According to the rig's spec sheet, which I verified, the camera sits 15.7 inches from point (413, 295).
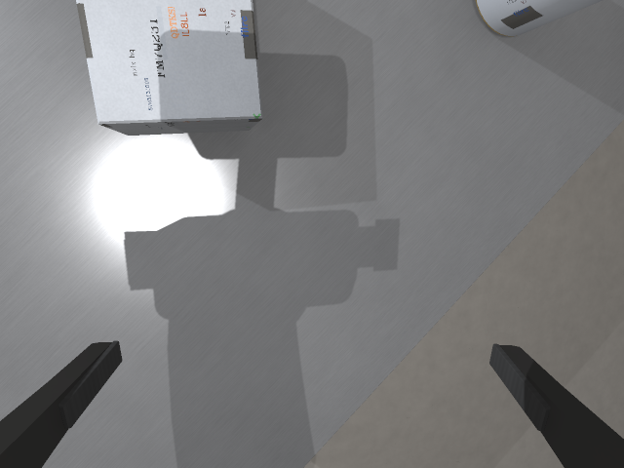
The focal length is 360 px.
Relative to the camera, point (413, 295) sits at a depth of 15.7 inches.
